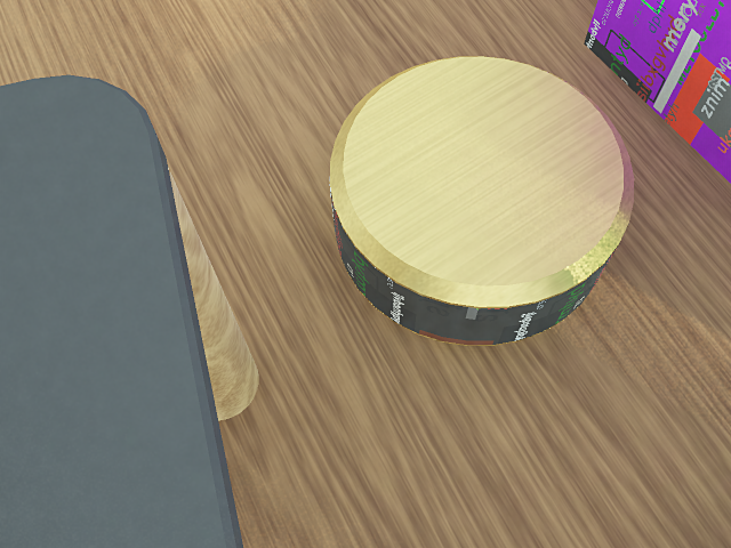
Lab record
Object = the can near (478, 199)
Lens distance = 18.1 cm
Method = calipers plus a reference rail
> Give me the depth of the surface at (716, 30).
19.6 cm
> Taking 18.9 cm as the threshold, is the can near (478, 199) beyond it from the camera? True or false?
False
